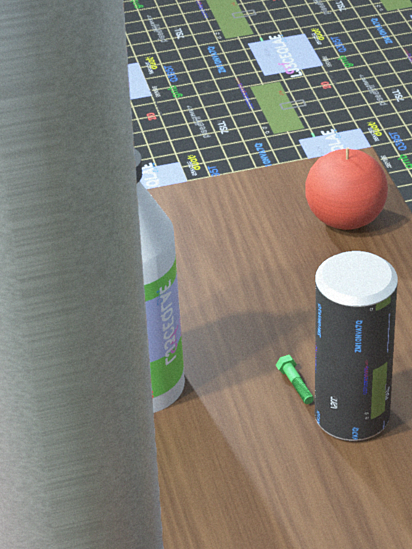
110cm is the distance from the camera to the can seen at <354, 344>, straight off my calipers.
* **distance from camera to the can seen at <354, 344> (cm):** 110
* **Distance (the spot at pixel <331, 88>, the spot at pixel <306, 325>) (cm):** 179
